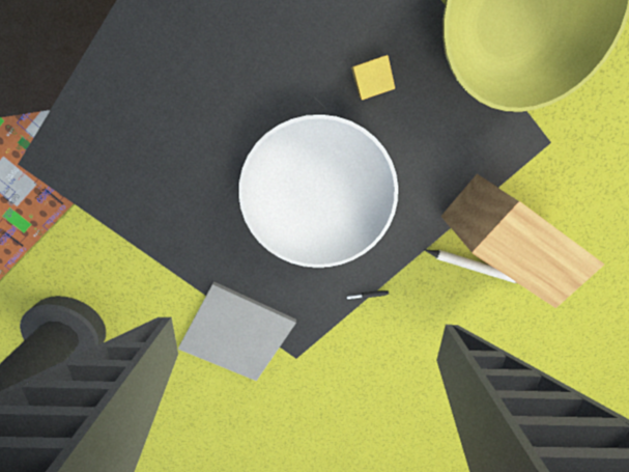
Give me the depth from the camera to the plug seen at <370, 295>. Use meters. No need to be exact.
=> The plug seen at <370, 295> is at a depth of 0.43 meters.
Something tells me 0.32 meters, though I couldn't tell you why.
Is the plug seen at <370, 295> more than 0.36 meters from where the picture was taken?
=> Yes
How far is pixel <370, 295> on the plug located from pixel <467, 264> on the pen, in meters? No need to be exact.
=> As the crow flies, pixel <370, 295> on the plug to pixel <467, 264> on the pen is 0.12 meters.
